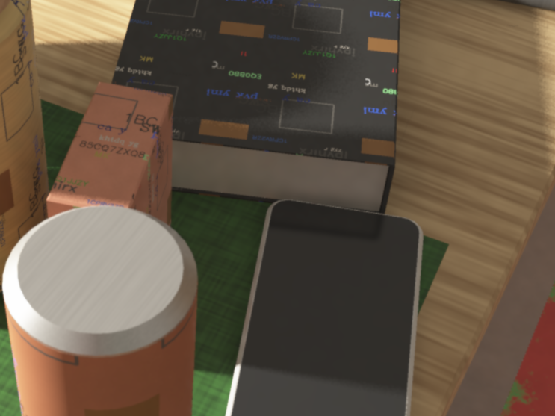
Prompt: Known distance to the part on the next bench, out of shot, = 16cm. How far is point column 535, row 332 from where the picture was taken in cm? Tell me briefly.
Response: Close to 167.4cm.

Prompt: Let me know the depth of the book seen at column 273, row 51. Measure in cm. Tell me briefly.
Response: It's 53.8cm away.

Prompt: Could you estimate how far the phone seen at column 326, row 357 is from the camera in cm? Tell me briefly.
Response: It's 45cm away.

